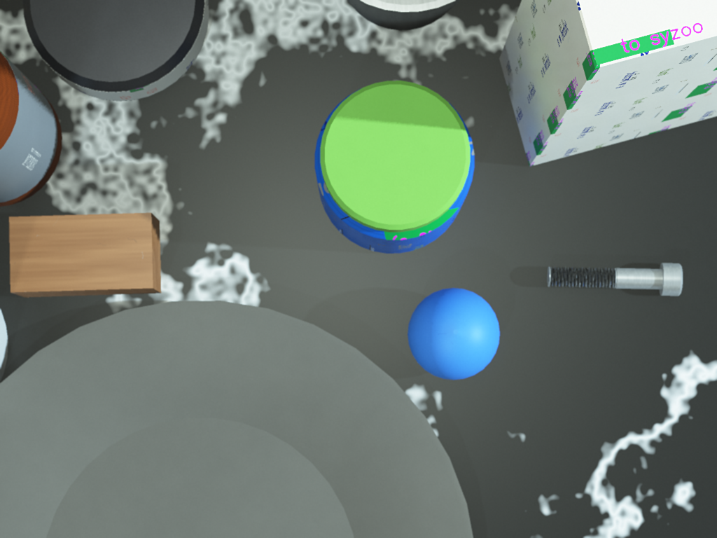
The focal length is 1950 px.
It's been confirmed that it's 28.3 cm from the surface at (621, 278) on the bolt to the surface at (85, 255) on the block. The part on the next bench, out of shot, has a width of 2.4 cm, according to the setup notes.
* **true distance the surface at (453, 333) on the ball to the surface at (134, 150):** 20.4 cm.
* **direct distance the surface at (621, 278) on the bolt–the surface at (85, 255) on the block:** 28.3 cm.
